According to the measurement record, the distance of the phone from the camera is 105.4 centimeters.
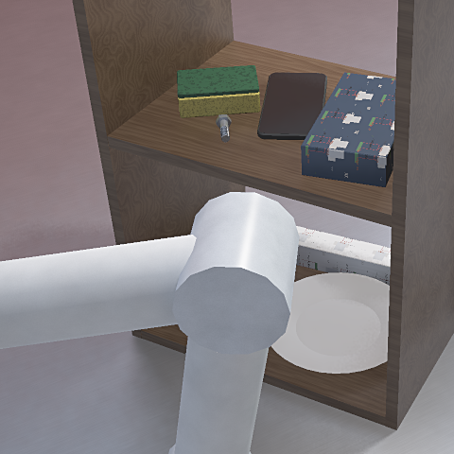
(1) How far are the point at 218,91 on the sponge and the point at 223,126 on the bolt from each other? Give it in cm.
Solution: about 4.6 centimeters
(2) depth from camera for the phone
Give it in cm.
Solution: 105.4 centimeters
